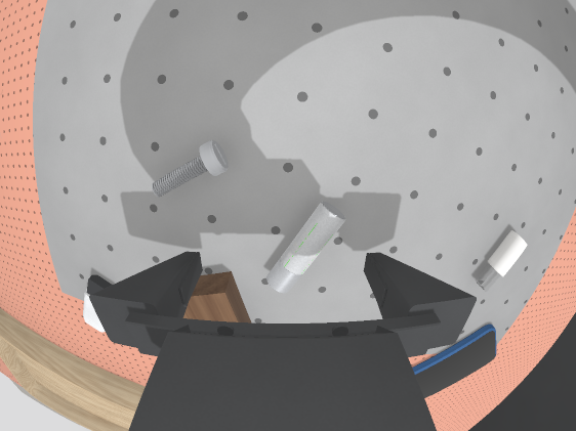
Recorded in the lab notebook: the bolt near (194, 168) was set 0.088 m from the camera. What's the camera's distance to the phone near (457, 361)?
around 0.143 m

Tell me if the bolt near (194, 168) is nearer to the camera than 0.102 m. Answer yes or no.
yes

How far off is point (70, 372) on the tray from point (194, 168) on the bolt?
around 0.21 m

